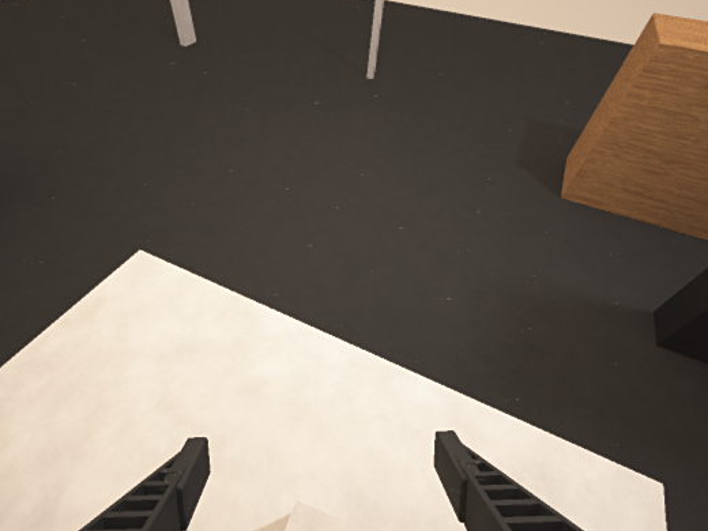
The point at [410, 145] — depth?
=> 212.8 centimeters
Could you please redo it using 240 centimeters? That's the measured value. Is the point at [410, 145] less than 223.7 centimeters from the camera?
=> no
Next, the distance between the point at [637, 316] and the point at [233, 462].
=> 176.4 centimeters
